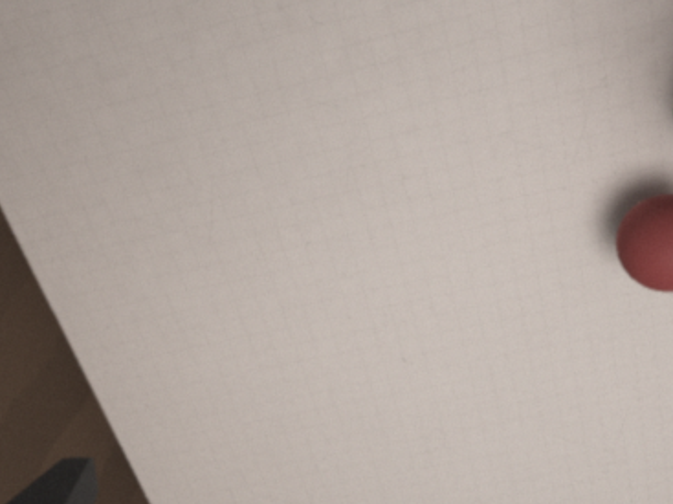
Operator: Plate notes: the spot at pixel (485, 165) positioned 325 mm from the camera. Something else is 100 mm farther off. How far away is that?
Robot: 425 mm
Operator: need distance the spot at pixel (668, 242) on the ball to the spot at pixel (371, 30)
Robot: 159 mm
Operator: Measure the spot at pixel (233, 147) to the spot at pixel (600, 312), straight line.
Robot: 205 mm
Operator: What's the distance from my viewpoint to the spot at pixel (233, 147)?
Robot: 329 mm
